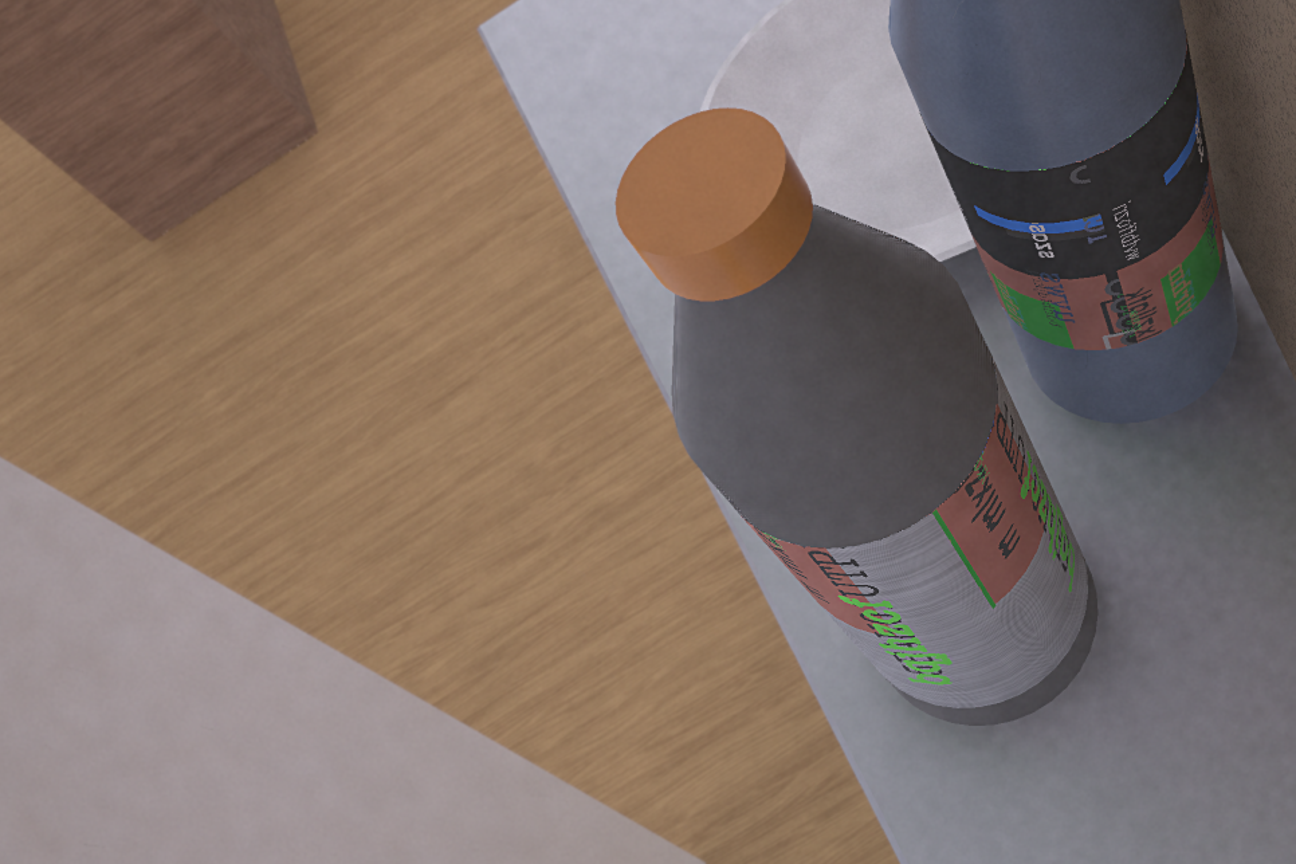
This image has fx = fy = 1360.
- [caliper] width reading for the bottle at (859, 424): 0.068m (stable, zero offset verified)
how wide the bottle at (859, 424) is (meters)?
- 0.068m.
